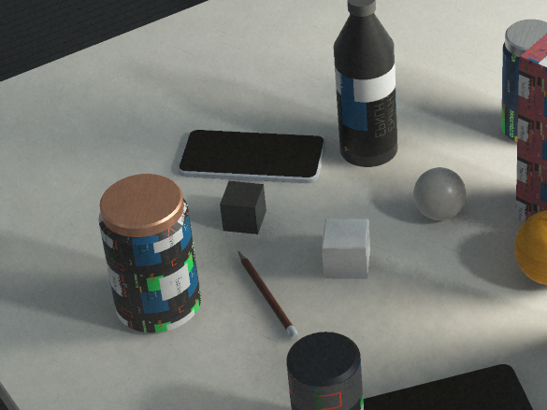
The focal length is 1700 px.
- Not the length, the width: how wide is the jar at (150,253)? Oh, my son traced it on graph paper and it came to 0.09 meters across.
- 0.09 meters
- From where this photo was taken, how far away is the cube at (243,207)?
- About 1.91 meters
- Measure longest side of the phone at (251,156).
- About 0.17 meters
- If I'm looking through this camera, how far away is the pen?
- About 1.85 meters
